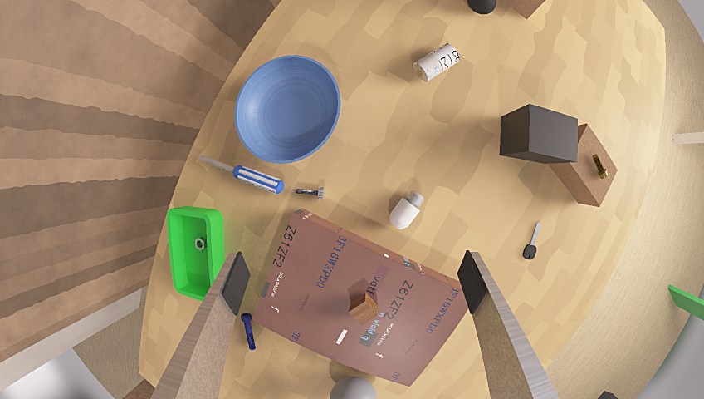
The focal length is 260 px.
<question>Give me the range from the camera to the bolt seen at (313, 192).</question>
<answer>The range from the camera to the bolt seen at (313, 192) is 29.2 centimetres.</answer>
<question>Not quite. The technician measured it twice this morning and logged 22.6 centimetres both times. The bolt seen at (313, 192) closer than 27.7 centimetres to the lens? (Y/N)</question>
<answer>Y</answer>
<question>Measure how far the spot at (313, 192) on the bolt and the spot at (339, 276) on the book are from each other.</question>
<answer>Measured point to point, the spot at (313, 192) on the bolt and the spot at (339, 276) on the book are 7.5 centimetres apart.</answer>
